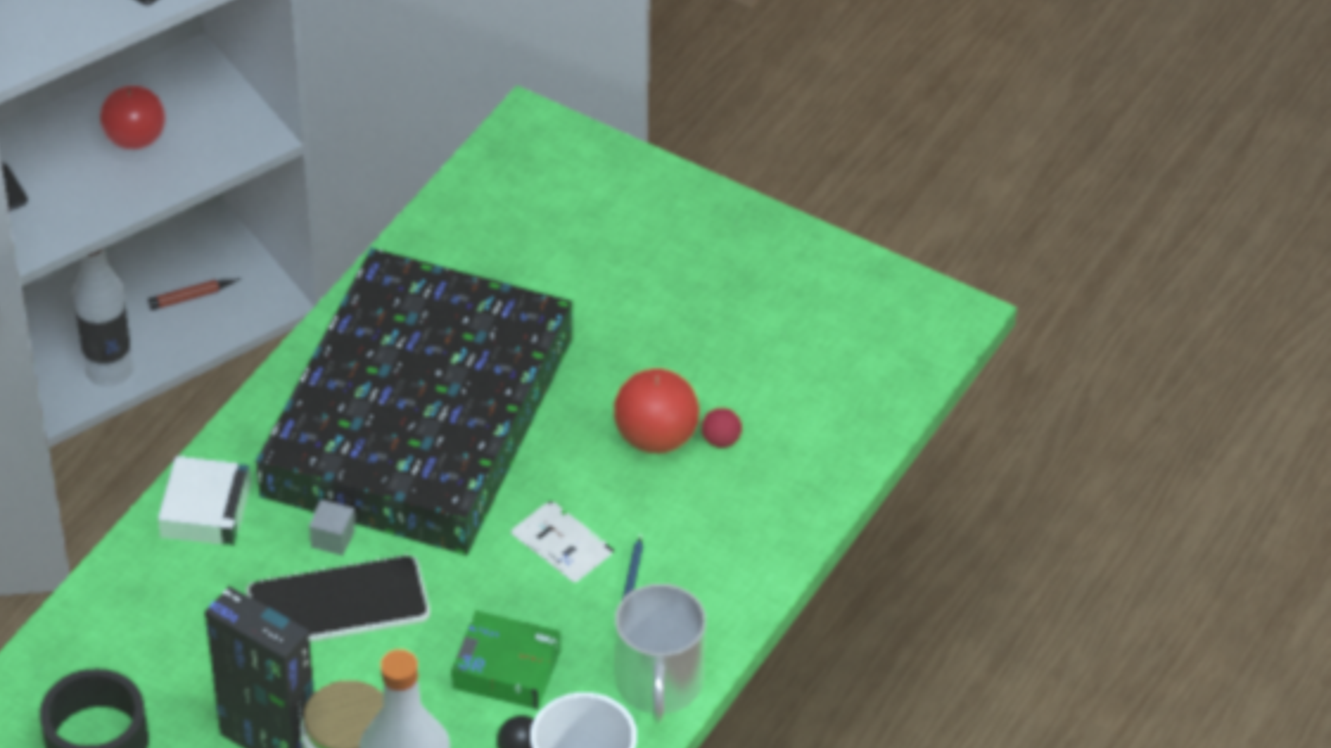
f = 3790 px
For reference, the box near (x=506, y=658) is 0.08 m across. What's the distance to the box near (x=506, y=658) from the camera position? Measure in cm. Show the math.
Real size = 8.0 cm (given)
Edge pixels: (461, 648), (551, 671)
Size in the image = sqrt((551 - 461)**2 + (671 - 648)**2) = 93 px
Distance = focal length * real size / size in the image = 3790 * 8.0 / 93 = 326.0 cm
